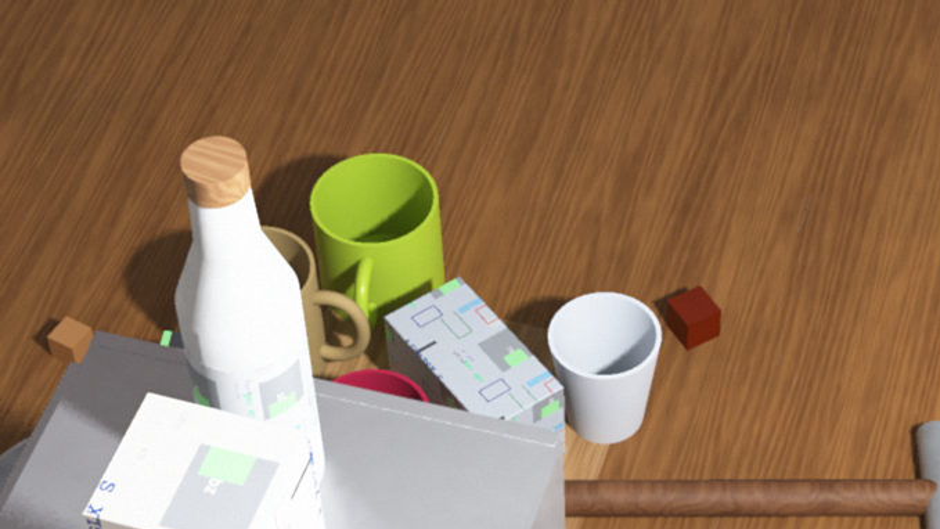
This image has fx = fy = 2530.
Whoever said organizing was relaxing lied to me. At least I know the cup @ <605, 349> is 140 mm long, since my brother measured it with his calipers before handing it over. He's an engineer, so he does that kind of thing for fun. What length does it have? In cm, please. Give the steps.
Physical size ~ 14.0 cm (from the question)
No estimate is needed, so the answer is 14.0 cm.
